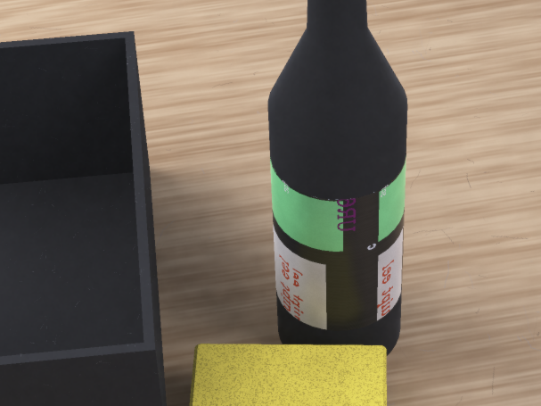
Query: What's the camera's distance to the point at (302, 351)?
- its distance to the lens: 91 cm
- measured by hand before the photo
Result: The depth of the point at (302, 351) is 91 cm.
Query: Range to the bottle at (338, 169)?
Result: The z-distance from the camera to the bottle at (338, 169) is 83 cm.
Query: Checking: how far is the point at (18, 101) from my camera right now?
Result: The camera is separated from the point at (18, 101) by 100 cm.
